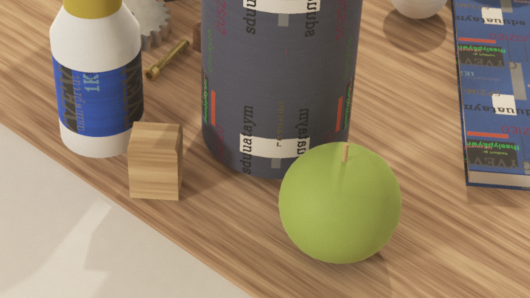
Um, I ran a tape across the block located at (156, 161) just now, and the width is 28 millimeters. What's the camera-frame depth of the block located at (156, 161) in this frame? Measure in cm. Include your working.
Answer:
Real size = 2.8 cm (as stated)
Opposite edges: (127, 159), (183, 162)
Size in the image = sqrt((183 - 127)^2 + (162 - 159)^2) = 56 px
Focal length: about 1090 px
Depth = focal length * real size / size in the image = 1090 * 2.8 / 56 = 54.5 cm
